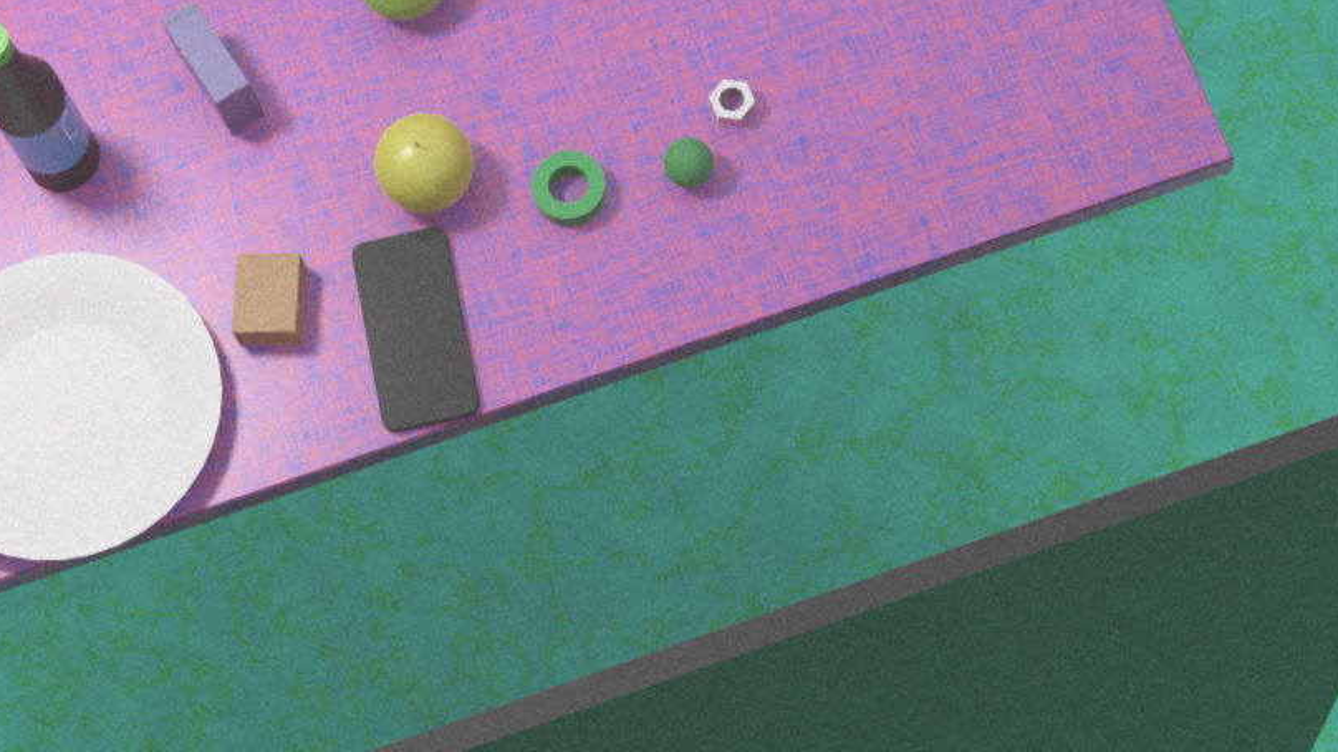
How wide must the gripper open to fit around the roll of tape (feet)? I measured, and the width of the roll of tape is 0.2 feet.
0.2 feet
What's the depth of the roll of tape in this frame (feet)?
roughly 8.9 feet
